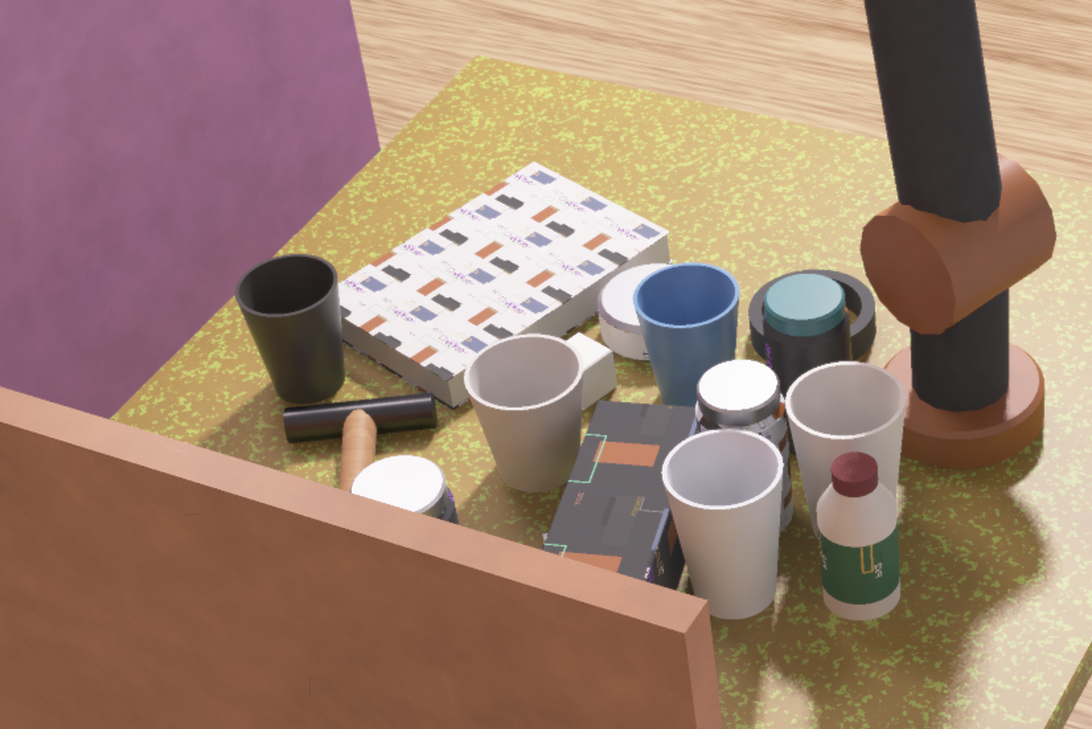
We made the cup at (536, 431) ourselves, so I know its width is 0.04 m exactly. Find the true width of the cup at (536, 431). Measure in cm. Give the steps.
Real size = 4.0 cm (as stated)
There's nothing to calculate: the width is 4.0 cm.
